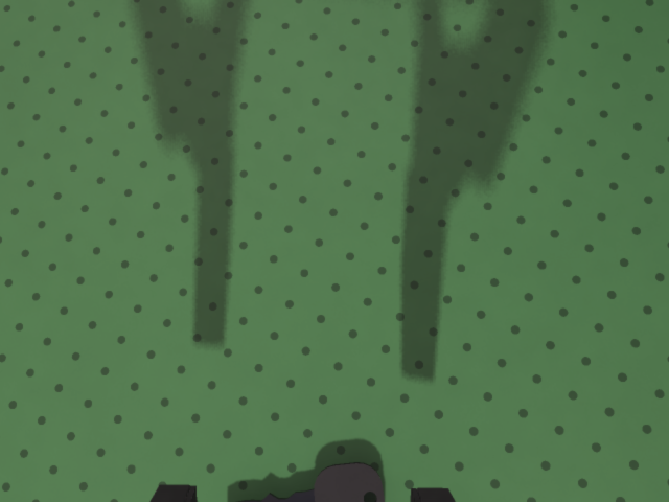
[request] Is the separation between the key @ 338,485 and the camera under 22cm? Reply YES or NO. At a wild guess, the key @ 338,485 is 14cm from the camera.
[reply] YES
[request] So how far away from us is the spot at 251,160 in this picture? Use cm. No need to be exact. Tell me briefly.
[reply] The spot at 251,160 is at a depth of 22cm.
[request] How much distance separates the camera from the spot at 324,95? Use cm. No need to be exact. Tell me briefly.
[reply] The spot at 324,95 is at a depth of 22cm.
